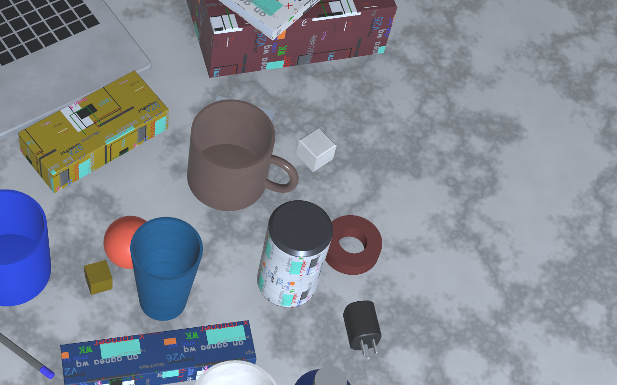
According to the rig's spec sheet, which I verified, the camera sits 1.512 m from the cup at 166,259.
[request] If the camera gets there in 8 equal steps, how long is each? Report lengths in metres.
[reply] 0.189 m.
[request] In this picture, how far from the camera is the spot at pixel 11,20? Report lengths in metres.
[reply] Approximately 1.726 m.
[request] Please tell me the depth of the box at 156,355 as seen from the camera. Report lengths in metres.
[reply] Approximately 1.452 m.
